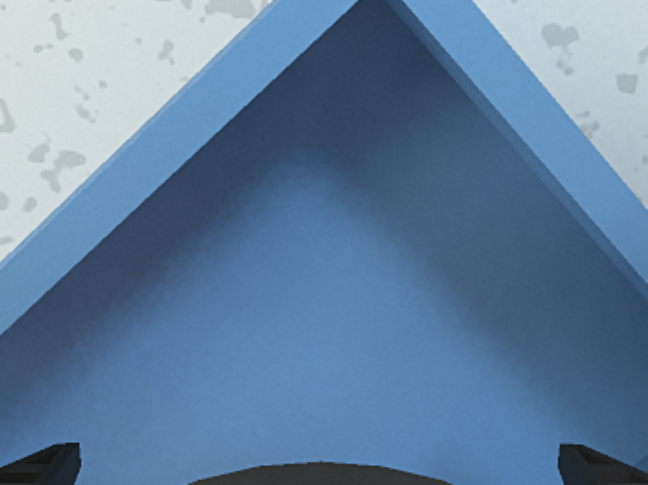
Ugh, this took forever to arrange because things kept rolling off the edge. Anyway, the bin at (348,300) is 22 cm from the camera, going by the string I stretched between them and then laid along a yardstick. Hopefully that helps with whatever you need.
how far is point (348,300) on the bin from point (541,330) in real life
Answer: around 5.5 cm
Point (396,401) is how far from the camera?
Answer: around 23.1 cm
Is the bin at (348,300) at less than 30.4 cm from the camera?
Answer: yep
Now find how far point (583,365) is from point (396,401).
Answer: around 5.5 cm
